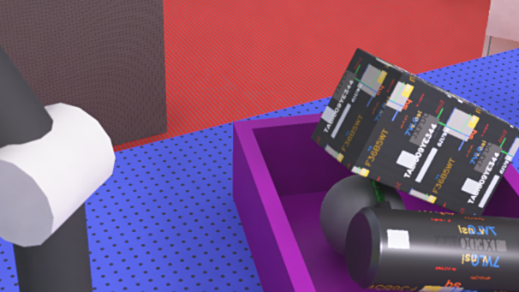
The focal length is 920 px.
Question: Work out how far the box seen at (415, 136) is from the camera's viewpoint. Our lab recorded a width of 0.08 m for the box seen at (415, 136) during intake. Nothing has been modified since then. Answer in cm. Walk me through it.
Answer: Real size ≈ 8.0 cm, as given
Opposite edges: (393, 186), (440, 88)
Size in pixels = √((440 - 393)² + (186 - 88)²) = 109 px
Distance = focal length · real size / size in pixels = 920 · 8.0 / 109 = 67.5 cm
